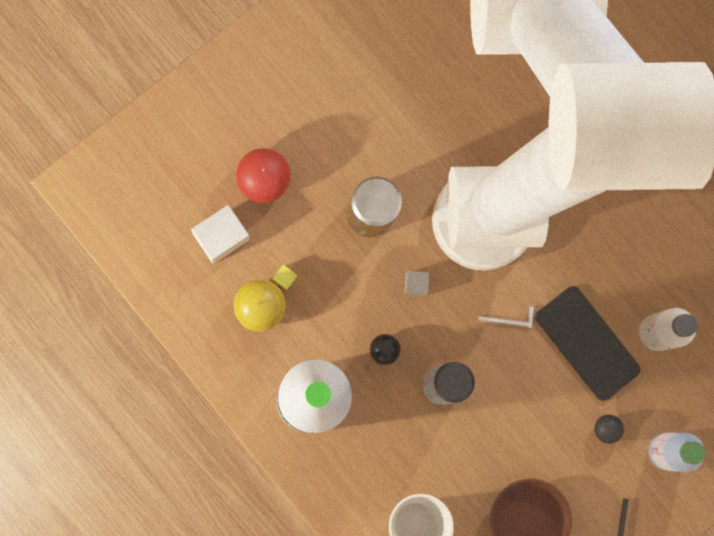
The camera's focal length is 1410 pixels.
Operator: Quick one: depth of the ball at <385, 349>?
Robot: 191.3 cm.
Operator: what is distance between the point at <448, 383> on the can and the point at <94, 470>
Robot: 114.2 cm.
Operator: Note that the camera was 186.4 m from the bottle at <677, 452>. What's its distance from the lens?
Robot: It looks closer to 186.4 cm, so I'd double-check that 186.4 m.
